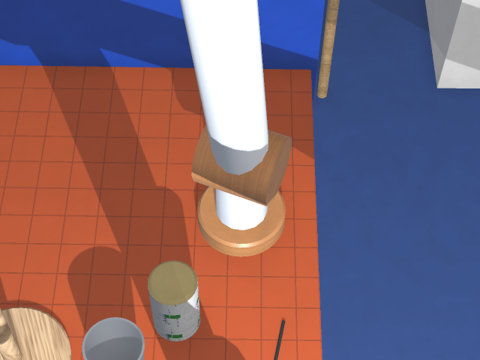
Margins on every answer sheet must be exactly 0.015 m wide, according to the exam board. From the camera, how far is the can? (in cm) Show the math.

Actual span ≈ 6.3 cm
Edge pixels: (150, 302), (198, 298)
Apparent span = √((198 − 150)² + (302 − 298)²) = 48 px
Focal length ≈ 930 px
Distance from the camera = focal length × actual span ÷ apparent span = 930 × 6.3 ÷ 48 = 122.1 cm
